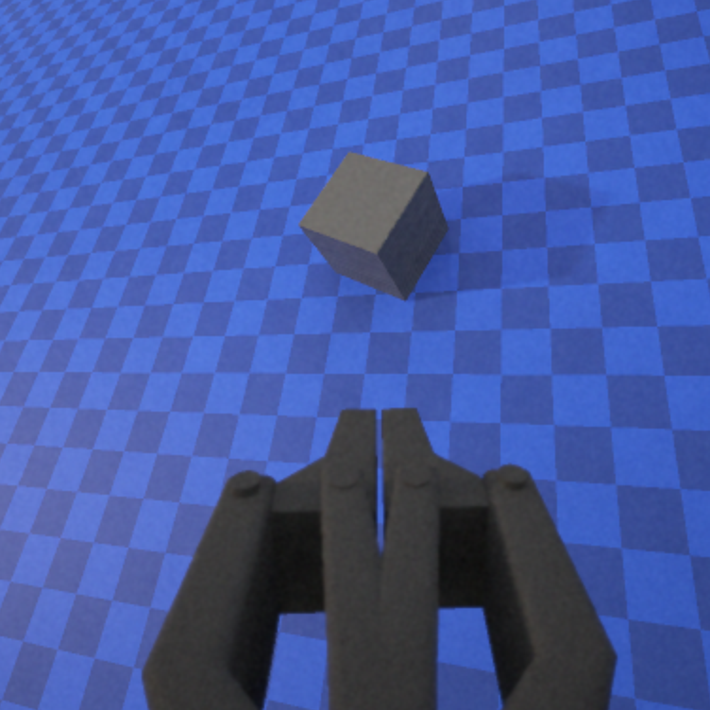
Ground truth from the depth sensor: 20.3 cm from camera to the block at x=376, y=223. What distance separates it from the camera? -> The z-distance from the camera to the block at x=376, y=223 is 20.3 cm.
